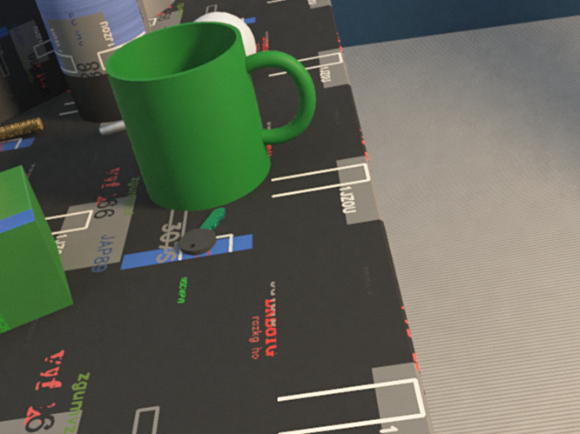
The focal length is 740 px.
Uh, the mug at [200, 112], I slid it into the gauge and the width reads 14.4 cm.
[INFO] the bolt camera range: 73.6 cm.
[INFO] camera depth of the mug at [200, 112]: 53.3 cm.
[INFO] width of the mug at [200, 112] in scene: 14.4 cm.
